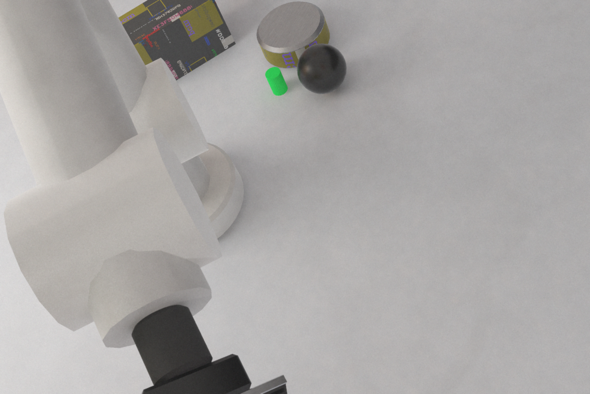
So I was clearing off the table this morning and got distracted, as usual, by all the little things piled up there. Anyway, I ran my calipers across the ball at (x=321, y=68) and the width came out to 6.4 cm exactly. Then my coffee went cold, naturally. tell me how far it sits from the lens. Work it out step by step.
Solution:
True size = 6.4 cm (given)
Opposite edges: (297, 68), (346, 68)
Size in pixels = 346 - 297 = 49 px
Focal length: about 800 px
Depth = focal length * true size / size in pixels = 800 * 6.4 / 49 = 104.5 cm
